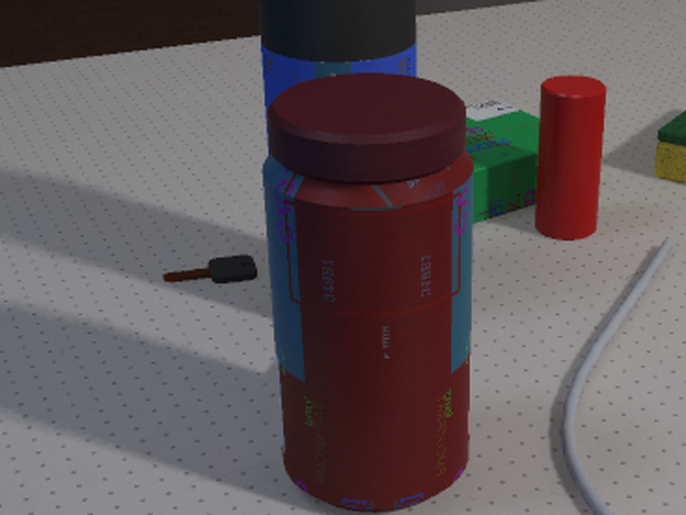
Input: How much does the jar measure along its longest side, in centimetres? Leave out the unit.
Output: 13.9
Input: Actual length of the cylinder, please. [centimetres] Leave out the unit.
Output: 7.6
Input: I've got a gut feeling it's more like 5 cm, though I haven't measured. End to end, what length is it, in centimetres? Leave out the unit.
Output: 7.6
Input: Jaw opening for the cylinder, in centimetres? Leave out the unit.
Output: 2.9
